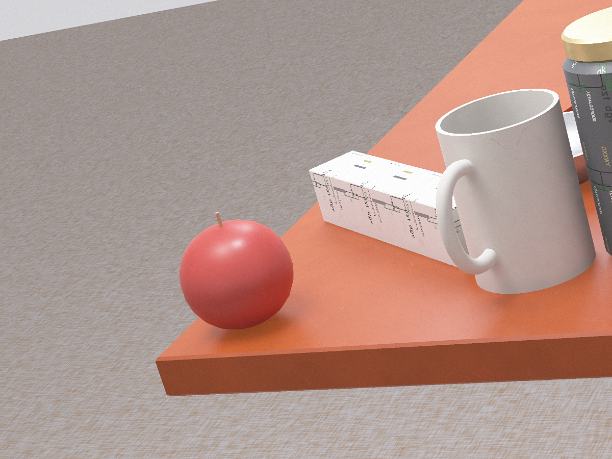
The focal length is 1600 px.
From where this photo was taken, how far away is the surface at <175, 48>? That's 5.824 m.
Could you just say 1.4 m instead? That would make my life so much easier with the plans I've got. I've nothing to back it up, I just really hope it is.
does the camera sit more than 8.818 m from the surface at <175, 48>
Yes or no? no
